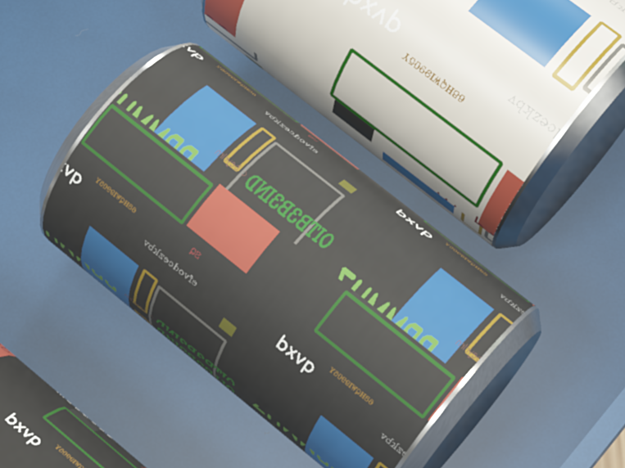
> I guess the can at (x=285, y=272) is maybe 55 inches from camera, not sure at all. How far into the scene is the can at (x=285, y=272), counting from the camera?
Depth: 17.7 inches.
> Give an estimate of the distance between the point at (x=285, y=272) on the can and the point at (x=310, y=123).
I get 3.7 inches.
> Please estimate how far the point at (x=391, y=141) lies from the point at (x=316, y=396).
~3 inches
